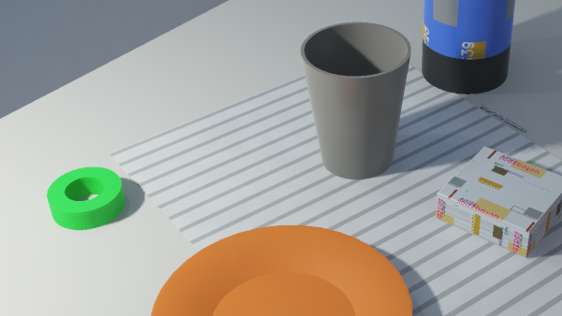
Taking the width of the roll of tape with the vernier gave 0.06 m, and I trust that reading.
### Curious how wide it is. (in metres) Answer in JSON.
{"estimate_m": 0.06}

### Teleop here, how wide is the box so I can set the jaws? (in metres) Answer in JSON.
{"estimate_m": 0.091}

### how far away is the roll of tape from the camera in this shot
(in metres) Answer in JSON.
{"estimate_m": 0.761}

